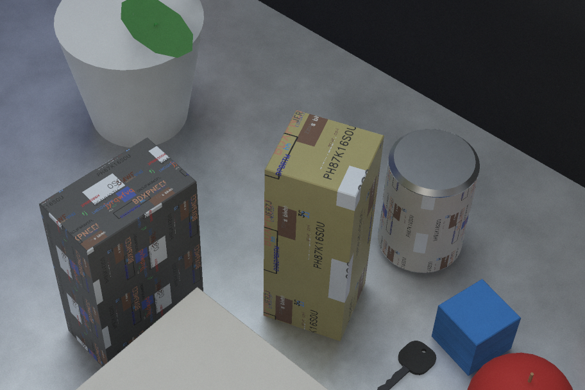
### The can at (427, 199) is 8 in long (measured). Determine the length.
8 in

